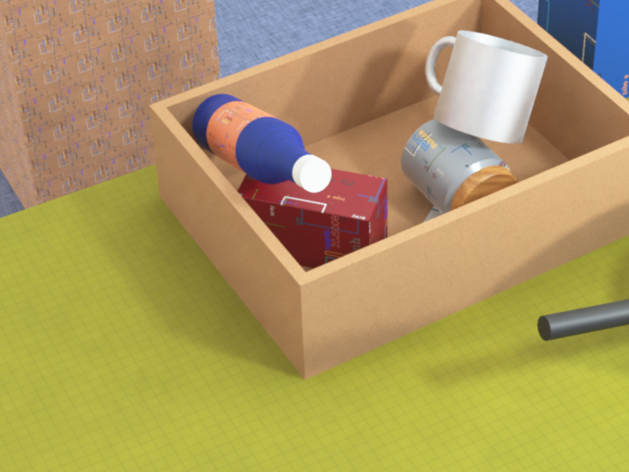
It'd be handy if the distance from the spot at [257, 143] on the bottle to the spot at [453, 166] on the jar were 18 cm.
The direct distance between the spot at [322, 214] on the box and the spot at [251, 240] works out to 9 cm.
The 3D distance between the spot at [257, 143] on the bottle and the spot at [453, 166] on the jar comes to 21 cm.
